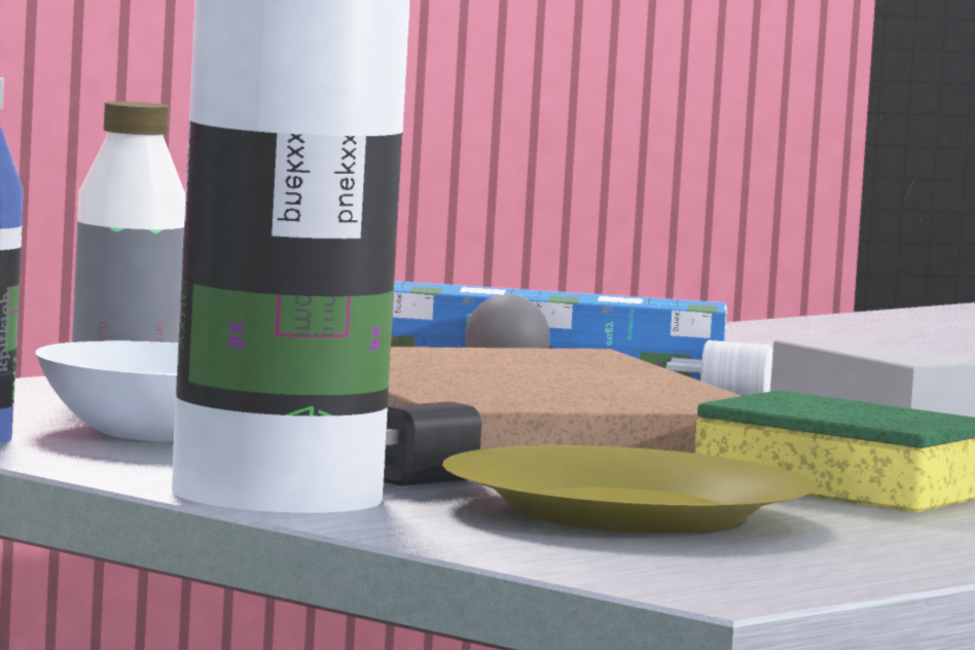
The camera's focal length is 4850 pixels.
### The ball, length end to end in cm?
4 centimetres.

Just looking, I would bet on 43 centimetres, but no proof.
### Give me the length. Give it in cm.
4 centimetres.

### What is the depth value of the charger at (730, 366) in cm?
242 centimetres.

